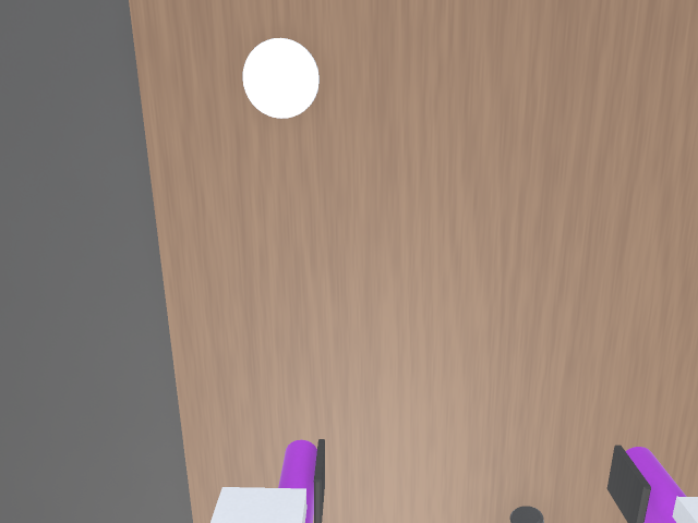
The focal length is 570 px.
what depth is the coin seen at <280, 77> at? Depth: 169 mm.
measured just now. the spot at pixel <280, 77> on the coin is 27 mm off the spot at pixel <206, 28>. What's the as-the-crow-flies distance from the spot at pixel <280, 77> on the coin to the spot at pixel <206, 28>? 27 mm
